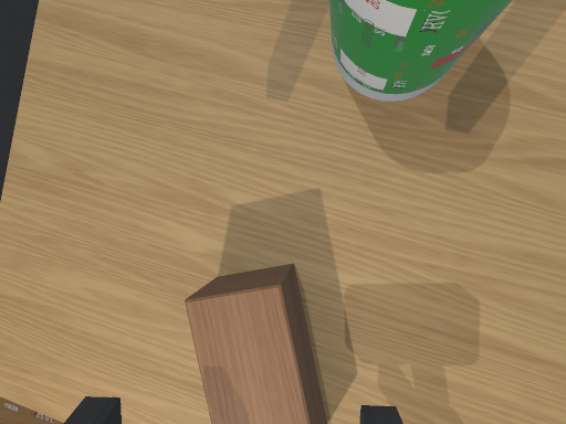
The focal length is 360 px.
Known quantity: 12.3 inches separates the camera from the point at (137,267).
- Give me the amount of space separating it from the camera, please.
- 12.3 inches.
